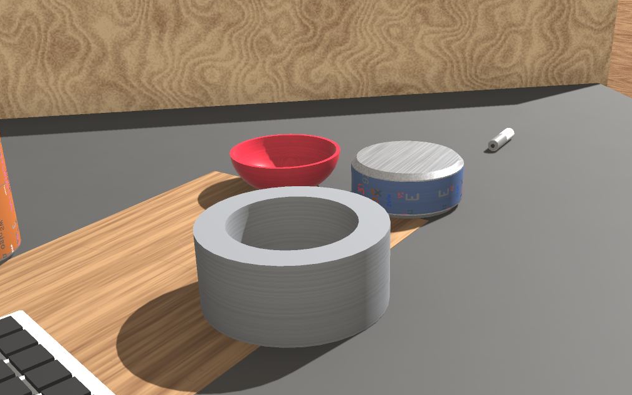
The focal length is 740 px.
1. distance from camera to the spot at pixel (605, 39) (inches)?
35
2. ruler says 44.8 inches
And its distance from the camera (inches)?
44.8
